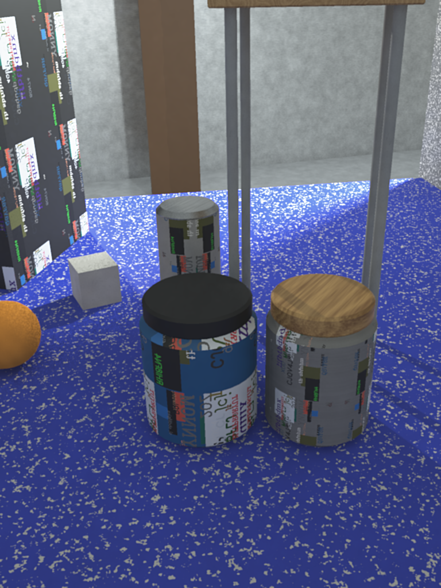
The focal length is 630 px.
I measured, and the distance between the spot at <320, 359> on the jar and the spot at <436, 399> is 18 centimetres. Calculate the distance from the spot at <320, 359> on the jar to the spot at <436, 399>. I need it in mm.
180
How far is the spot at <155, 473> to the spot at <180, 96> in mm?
3718
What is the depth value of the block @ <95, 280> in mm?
808
